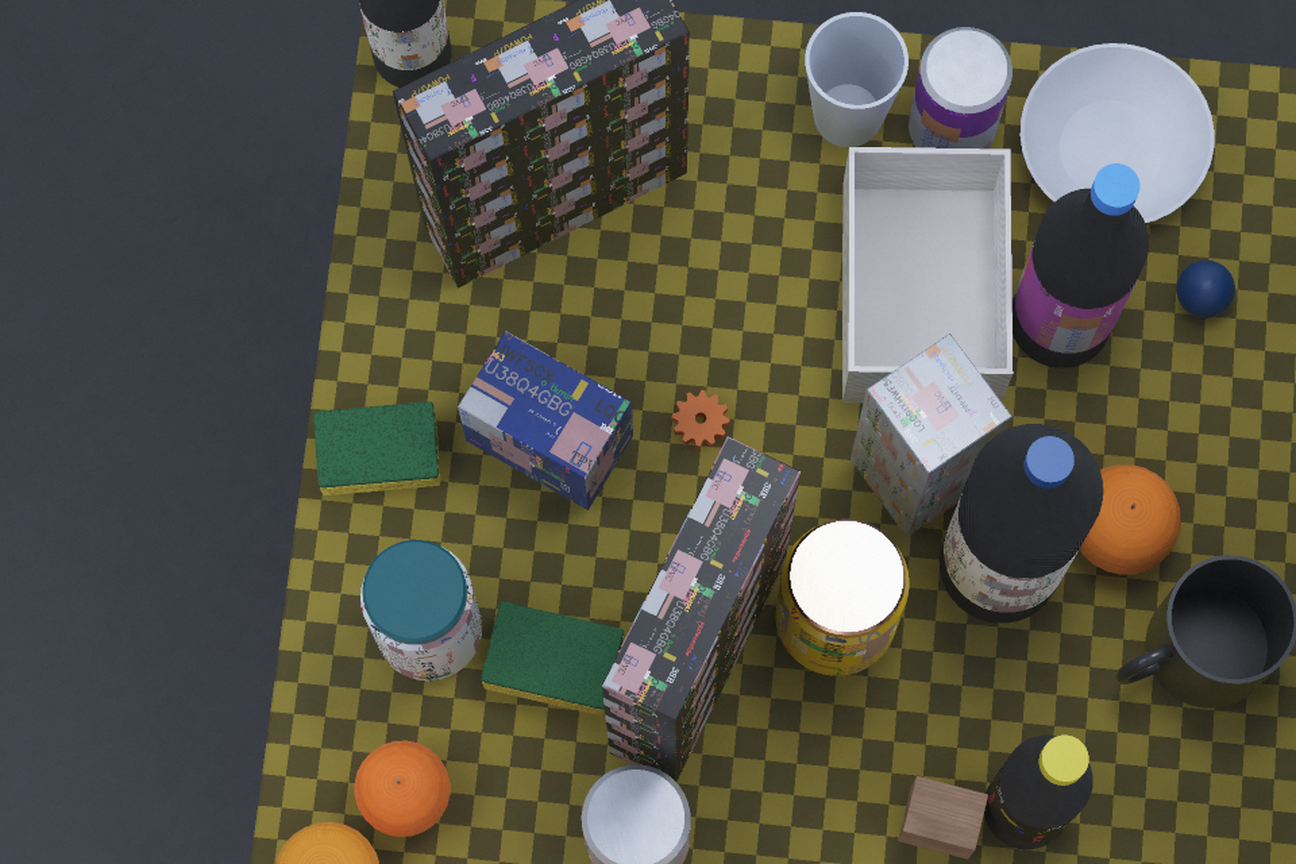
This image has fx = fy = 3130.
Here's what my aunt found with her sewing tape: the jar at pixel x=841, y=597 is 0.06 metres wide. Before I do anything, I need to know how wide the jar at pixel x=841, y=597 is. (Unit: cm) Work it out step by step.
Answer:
Actual size = 6.0 cm (given)
Answer: 6.0 cm
